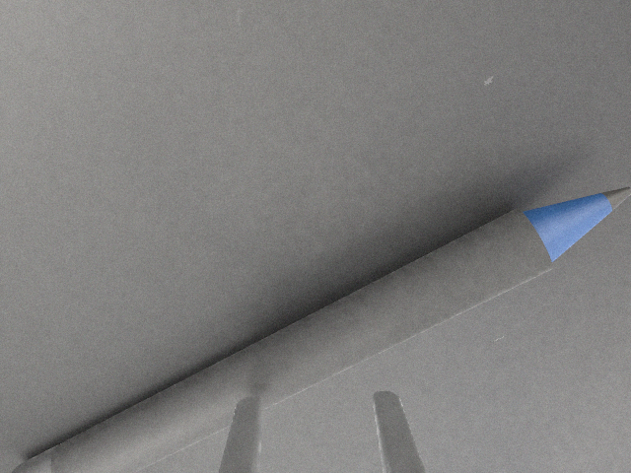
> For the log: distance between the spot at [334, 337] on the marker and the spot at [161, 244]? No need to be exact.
The vector from the spot at [334, 337] on the marker to the spot at [161, 244] has a length of 4 cm.
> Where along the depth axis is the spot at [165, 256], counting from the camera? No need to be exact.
The depth of the spot at [165, 256] is 9 cm.
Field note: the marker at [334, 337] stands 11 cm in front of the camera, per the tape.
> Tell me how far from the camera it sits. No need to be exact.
The distance between the lens and the marker at [334, 337] is 11 cm.
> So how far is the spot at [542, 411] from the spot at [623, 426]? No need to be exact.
In the real scene, the spot at [542, 411] and the spot at [623, 426] are separated by 7 cm, point to point.
